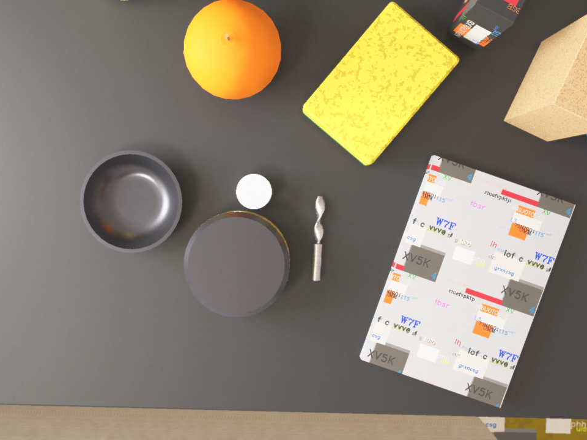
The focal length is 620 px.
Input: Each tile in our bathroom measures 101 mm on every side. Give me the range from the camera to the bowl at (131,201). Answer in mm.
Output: ~523 mm
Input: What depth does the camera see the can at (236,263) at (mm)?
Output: ~495 mm
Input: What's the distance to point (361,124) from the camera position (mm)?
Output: ~496 mm
